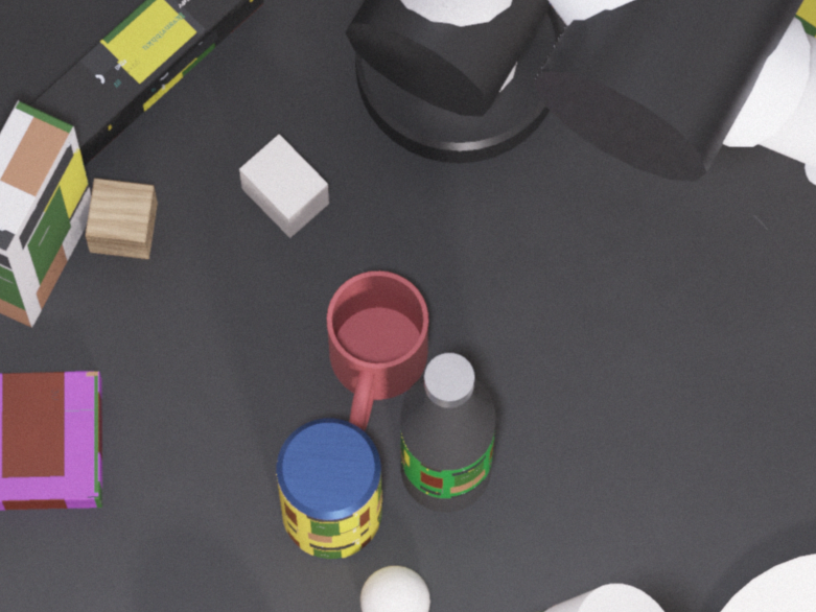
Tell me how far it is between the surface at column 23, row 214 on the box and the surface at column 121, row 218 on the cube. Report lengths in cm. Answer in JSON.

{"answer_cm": 15}

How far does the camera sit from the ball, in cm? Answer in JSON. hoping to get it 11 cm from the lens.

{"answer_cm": 252}

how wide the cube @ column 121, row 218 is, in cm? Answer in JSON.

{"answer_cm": 4}

